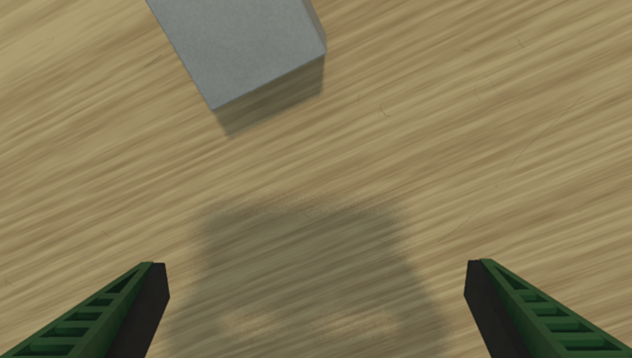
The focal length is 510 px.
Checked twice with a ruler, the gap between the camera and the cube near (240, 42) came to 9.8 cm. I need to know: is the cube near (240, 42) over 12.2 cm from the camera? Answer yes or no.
No

